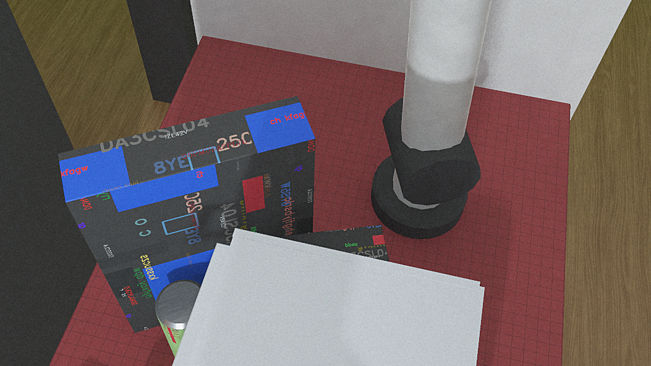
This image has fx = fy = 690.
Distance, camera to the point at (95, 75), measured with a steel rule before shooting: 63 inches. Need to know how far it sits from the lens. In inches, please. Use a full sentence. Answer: The depth of the point at (95, 75) is 63 inches.
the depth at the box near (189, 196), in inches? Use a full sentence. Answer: Along the camera's viewing axis, the box near (189, 196) is 17.4 inches out.
